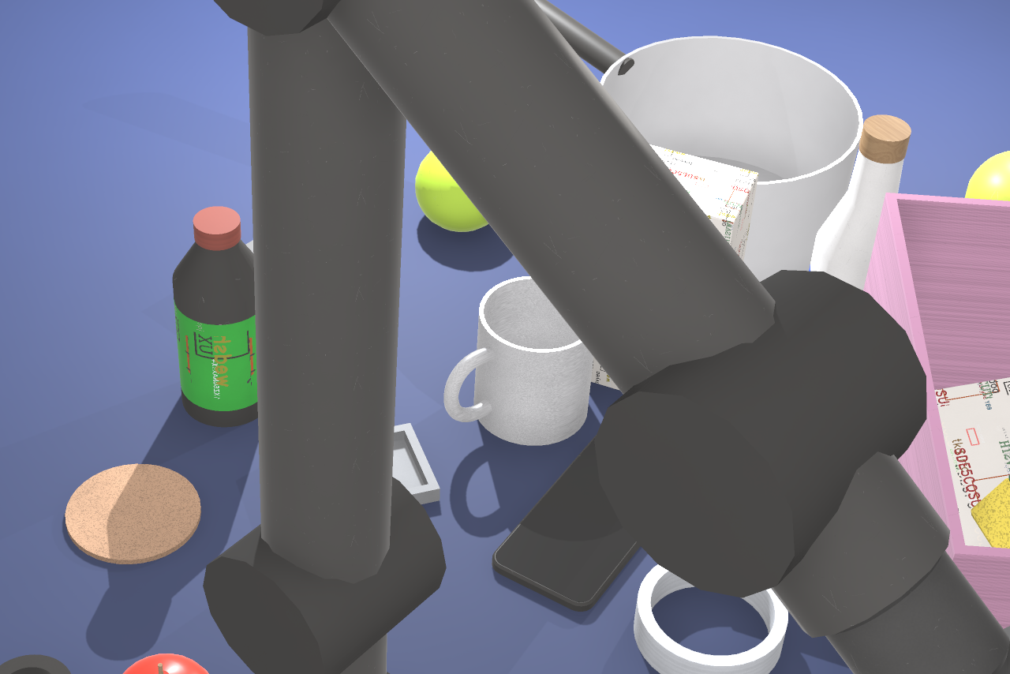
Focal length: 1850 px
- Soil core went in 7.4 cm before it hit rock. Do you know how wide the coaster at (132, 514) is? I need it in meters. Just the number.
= 0.086
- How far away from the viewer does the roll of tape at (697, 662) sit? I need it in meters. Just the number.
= 1.095
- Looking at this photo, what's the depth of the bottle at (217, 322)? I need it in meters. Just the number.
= 1.2
